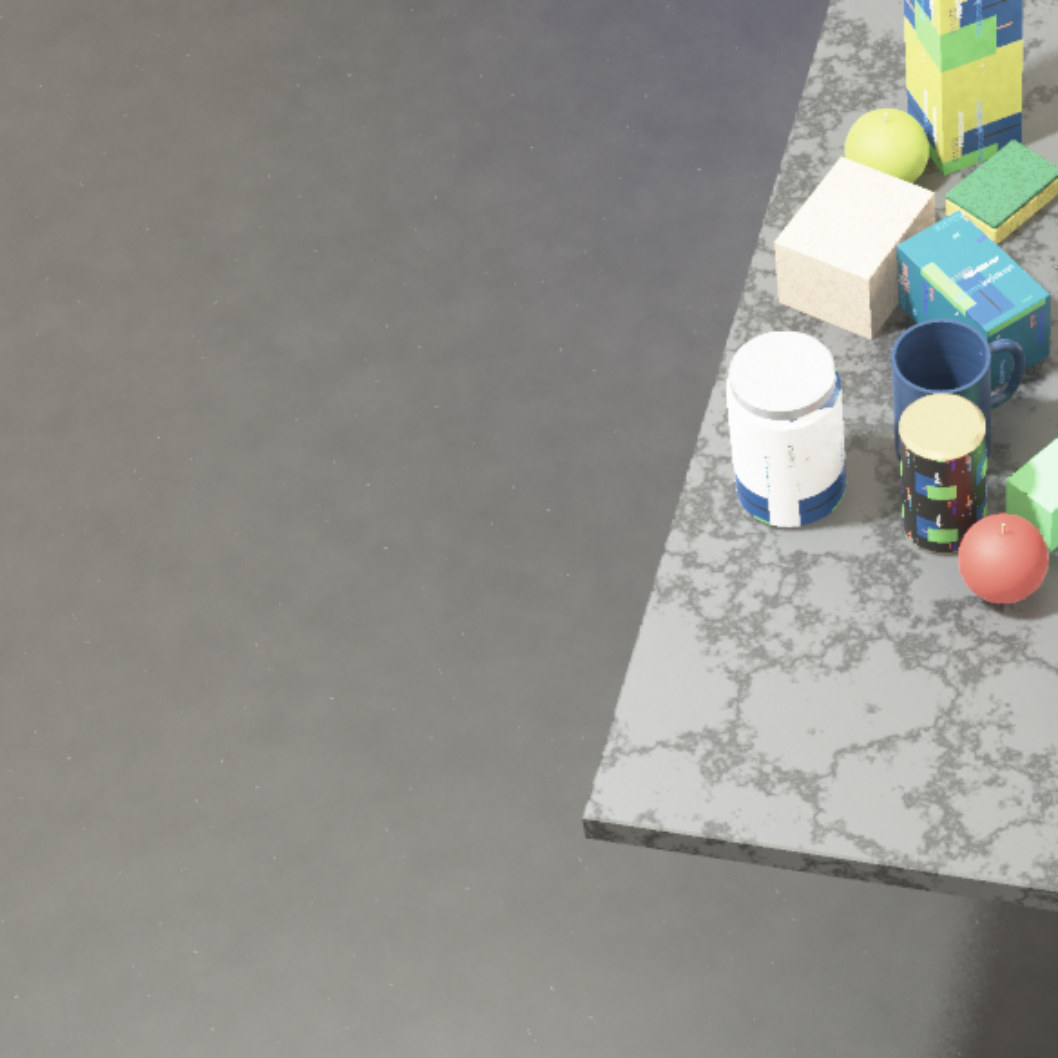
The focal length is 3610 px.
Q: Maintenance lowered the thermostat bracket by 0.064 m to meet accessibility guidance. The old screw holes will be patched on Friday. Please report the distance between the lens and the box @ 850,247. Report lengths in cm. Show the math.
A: Real size ≈ 9.5 cm
Edge pixels: (793, 218), (895, 265)
Apparent size = sqrt((895 - 793)^2 + (265 - 218)^2) = 112 px
Depth = focal length * real size / apparent size = 3610 * 9.5 / 112 = 306.2 cm
